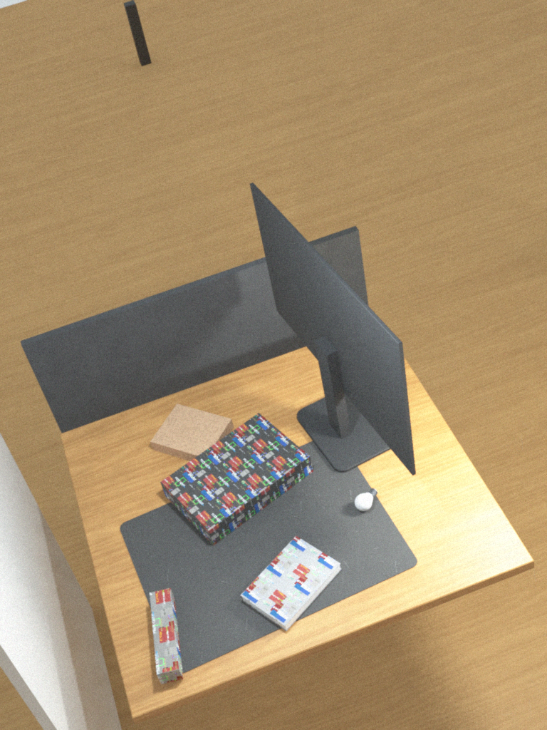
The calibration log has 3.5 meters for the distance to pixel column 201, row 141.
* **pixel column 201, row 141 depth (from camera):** 3.5 meters
